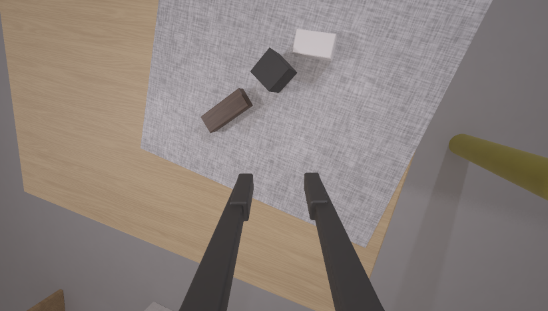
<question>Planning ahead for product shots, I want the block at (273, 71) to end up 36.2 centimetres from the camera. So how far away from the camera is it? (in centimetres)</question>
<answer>29 centimetres</answer>
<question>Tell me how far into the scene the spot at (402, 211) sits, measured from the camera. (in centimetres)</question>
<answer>112.4 centimetres</answer>
